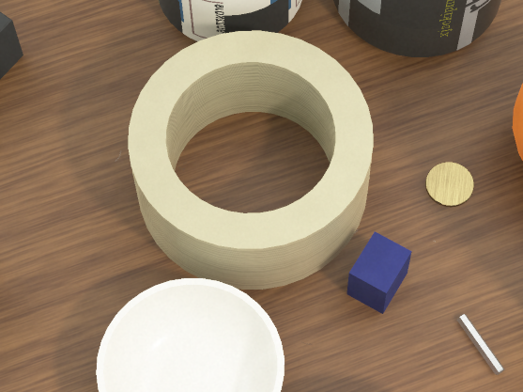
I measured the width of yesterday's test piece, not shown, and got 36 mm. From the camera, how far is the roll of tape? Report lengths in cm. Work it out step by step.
Physical size: about 10.6 cm
Edges: (130, 160), (371, 160)
Apparent size = 371 - 130 = 241 px
Focal length: about 1460 px
Distance = focal length * physical size / apparent size = 1460 * 10.6 / 241 = 64.2 cm
